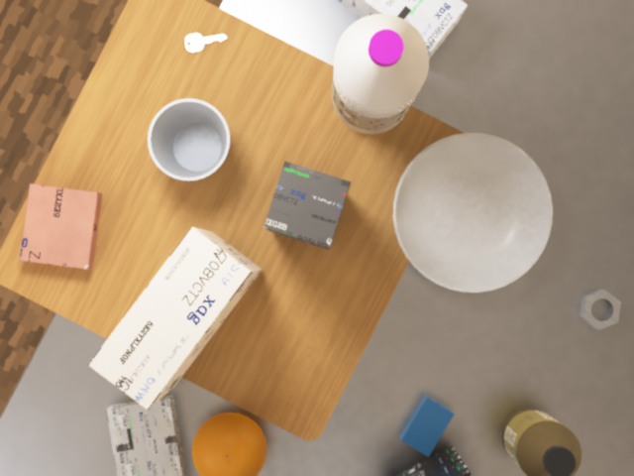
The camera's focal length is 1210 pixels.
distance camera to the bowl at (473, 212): 135cm
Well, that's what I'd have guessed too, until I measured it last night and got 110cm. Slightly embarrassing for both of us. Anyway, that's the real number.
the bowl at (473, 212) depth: 110cm
